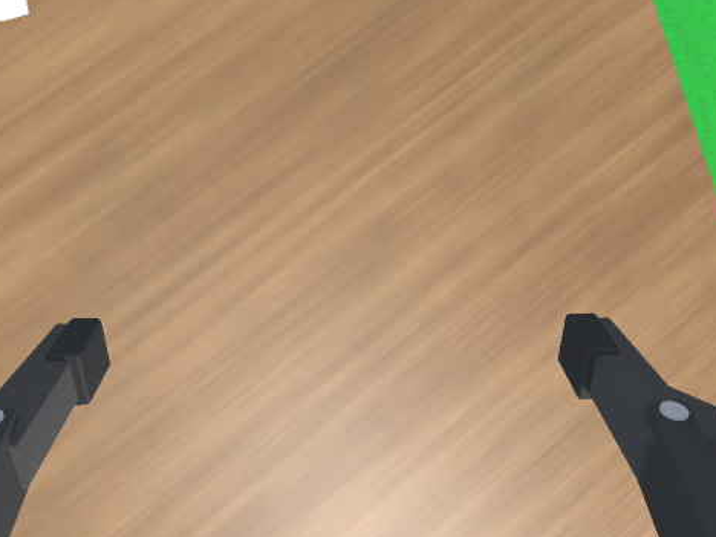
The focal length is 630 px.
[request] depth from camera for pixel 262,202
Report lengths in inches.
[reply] 8.2
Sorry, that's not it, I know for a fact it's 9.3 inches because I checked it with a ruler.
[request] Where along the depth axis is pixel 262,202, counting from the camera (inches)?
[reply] 9.3
